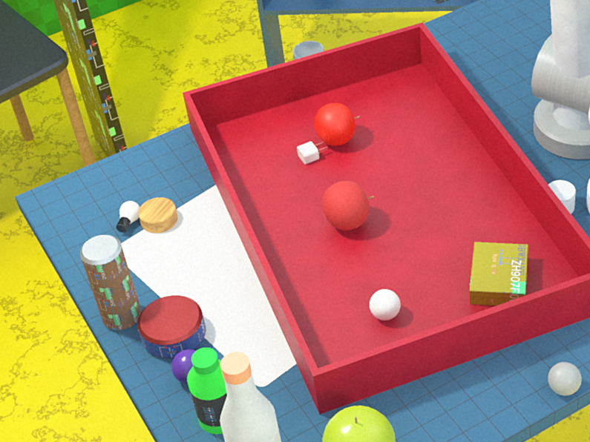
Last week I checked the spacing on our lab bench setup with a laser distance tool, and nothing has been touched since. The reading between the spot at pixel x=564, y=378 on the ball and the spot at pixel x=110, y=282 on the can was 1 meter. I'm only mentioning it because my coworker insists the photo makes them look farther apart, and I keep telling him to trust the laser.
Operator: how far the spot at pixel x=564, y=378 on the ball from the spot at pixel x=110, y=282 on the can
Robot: From the spot at pixel x=564, y=378 on the ball to the spot at pixel x=110, y=282 on the can it is 1 meter.
